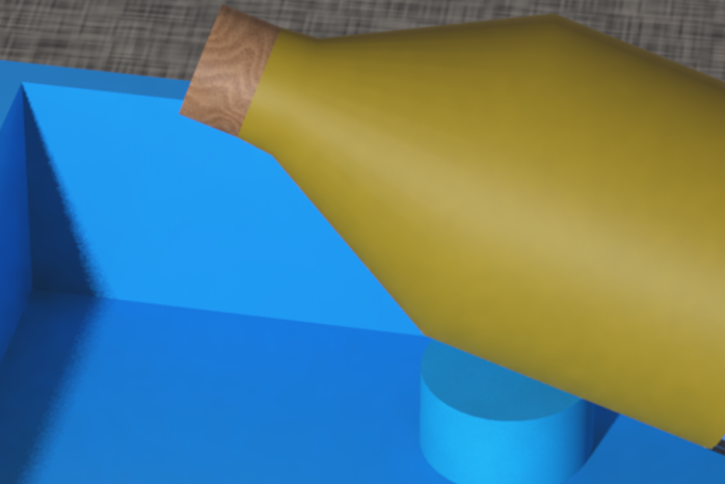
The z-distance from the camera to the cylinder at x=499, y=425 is 118 centimeters.
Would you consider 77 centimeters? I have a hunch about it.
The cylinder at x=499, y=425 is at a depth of 118 centimeters.
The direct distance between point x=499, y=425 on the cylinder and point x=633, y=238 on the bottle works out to 12 centimeters.
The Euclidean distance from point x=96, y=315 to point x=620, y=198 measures 23 centimeters.
